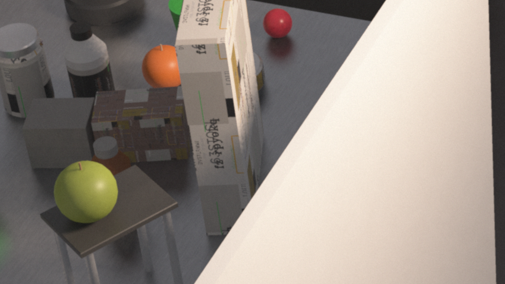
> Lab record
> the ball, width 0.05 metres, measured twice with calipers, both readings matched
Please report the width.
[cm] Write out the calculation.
Actual span ≈ 5.0 cm (as stated)
So the width is 5.0 cm.
